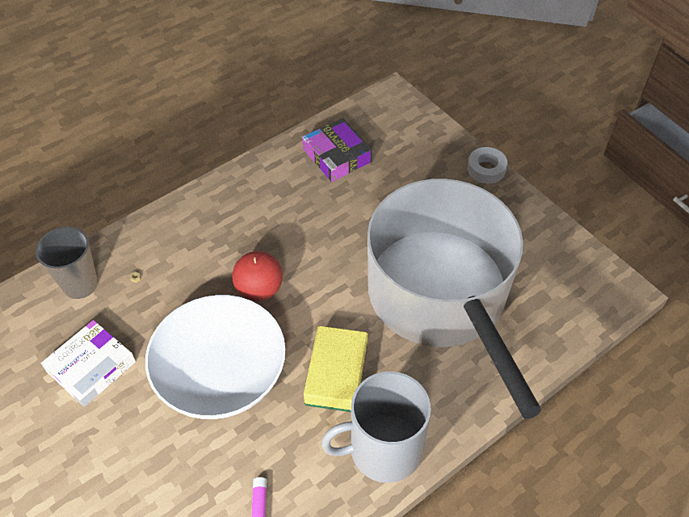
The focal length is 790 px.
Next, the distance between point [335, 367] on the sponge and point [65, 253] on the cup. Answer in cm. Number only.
41.1

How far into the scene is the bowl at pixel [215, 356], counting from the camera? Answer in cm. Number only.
104.7

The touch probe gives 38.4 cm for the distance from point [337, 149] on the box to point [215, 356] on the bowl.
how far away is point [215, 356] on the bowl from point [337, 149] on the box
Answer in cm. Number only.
38.4

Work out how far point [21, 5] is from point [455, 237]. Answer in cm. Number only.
191.1

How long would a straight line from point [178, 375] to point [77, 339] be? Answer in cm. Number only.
14.1

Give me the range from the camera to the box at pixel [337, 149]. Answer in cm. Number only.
123.1

